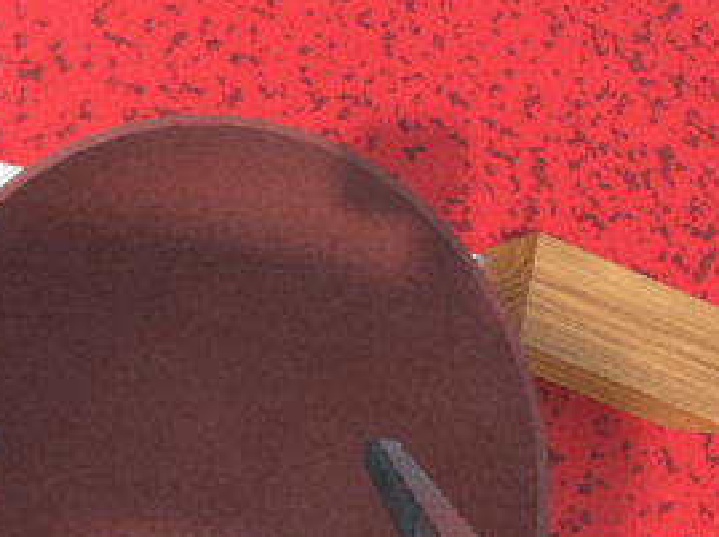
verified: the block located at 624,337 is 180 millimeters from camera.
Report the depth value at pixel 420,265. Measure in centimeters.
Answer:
14.7
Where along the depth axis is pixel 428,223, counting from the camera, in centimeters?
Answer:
13.7
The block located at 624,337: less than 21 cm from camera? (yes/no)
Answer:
yes
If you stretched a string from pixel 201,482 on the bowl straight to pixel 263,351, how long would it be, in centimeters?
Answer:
3.3
